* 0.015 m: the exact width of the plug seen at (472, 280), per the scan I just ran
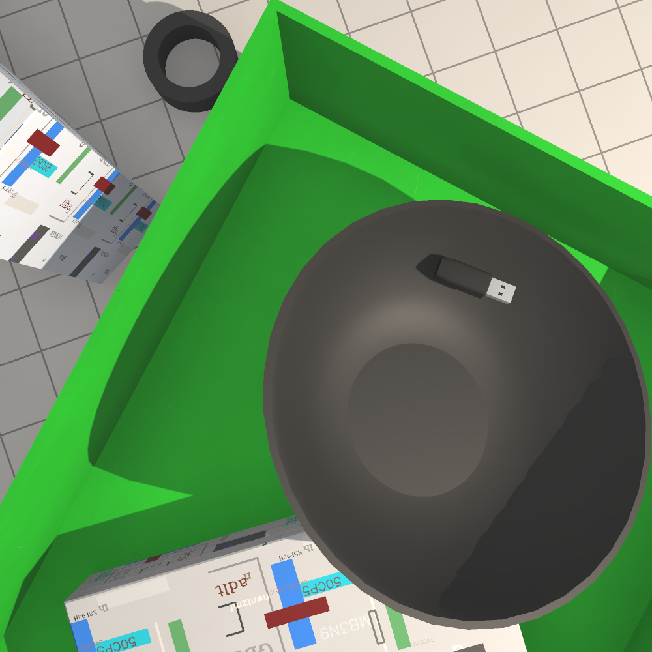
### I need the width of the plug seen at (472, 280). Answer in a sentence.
For the plug seen at (472, 280), the width is 0.015 m.

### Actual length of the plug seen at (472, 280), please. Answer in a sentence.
The longest visible dimension of the plug seen at (472, 280) is 0.046 m.

